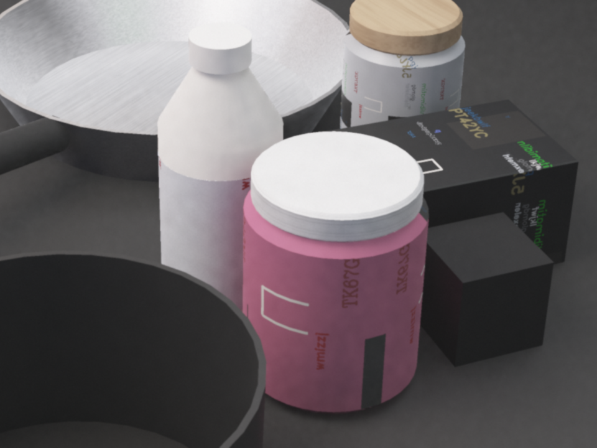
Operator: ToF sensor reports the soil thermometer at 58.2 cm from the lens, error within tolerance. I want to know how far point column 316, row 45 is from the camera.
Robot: 100.5 cm.
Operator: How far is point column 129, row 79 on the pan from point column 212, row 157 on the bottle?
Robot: 30.5 cm.
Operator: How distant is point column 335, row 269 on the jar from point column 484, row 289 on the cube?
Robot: 9.9 cm.
